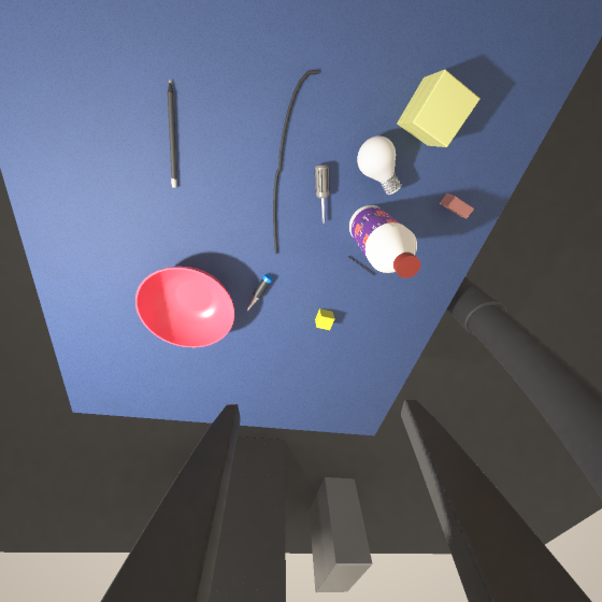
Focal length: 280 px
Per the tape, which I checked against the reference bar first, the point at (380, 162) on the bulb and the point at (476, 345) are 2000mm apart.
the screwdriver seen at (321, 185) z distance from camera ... 454mm
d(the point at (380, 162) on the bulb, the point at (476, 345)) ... 2000mm
